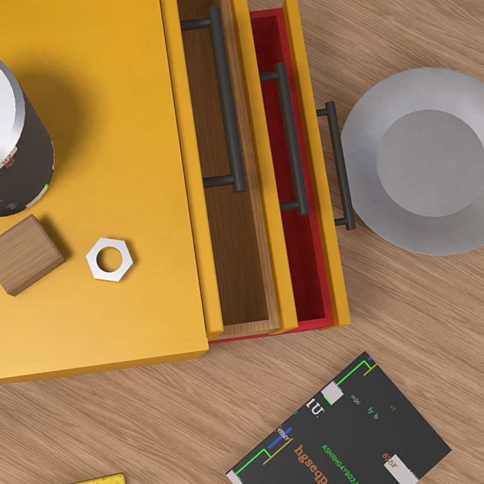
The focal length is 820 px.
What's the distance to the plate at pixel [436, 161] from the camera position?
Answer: About 111.5 cm.
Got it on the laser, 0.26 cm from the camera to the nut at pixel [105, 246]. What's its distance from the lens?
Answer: Roughly 51.2 cm. The 0.26 cm figure must have the wrong number or unit.
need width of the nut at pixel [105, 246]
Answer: Looks like 2.6 cm.
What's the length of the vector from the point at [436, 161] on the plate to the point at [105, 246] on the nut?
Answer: Around 72.7 cm, point to point.
